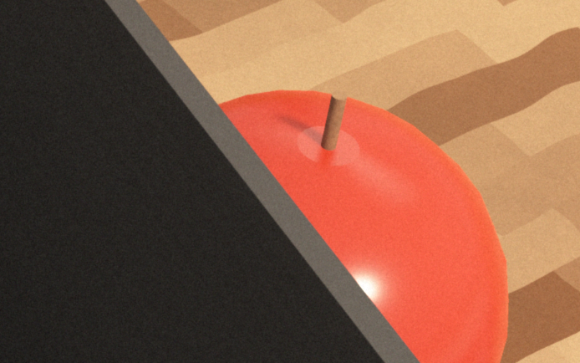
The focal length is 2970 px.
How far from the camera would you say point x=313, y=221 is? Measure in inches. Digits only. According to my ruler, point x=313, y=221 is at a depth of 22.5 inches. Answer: 22.5
